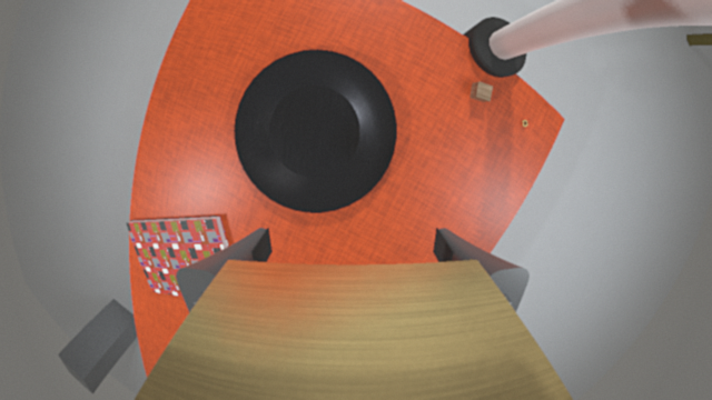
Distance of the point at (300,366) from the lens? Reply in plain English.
It's about 3.6 cm away.

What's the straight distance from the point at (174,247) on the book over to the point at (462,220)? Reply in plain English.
They're about 49 cm apart.

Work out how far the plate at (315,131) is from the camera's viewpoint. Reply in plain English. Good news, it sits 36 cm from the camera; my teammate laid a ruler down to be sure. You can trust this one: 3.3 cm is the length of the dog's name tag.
It's 36 cm, as stated.

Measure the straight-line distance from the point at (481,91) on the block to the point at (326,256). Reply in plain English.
I get 35.3 cm.

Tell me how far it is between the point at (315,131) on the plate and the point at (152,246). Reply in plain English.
It comes to 41 cm.

